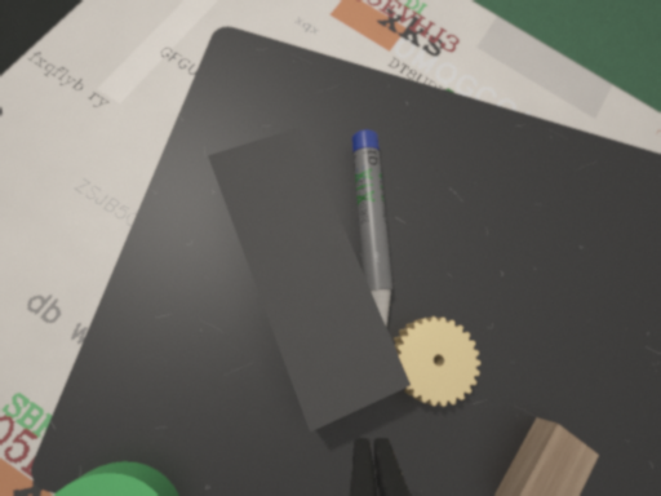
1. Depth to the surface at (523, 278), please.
Close to 9.7 inches.
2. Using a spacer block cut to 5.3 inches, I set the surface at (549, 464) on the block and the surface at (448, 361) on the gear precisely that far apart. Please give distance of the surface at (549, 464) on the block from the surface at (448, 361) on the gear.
No need to estimate: it's 5.3 inches.
